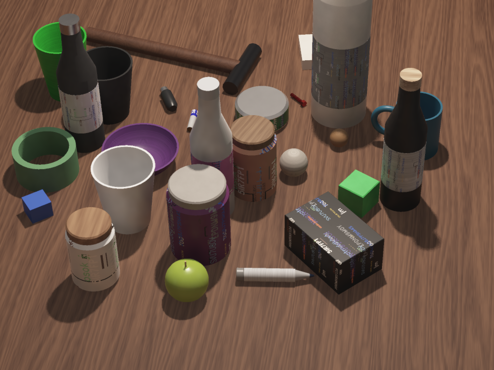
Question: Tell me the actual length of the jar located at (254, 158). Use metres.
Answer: Approx. 0.13 metres.

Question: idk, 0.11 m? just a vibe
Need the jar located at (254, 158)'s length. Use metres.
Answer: Approx. 0.13 metres.

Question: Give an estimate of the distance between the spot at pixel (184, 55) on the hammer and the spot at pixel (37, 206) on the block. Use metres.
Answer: Approx. 0.41 metres.

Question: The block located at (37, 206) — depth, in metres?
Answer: Approx. 1.81 metres.

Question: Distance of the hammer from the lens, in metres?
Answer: Approx. 2.08 metres.

